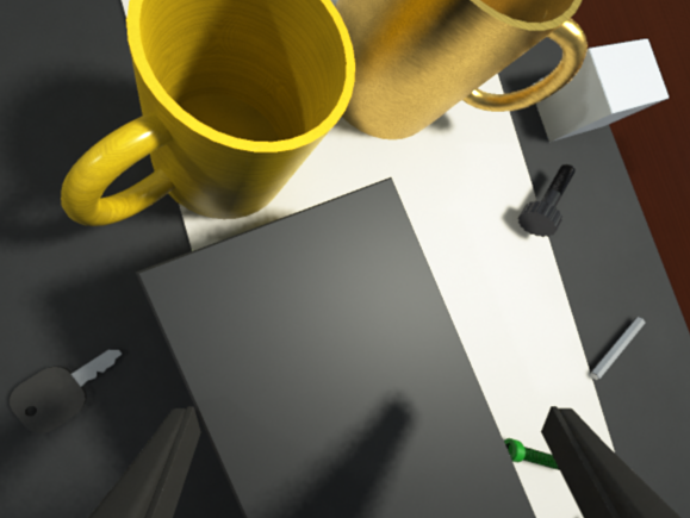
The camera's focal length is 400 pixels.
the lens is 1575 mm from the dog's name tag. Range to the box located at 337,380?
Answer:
About 137 mm
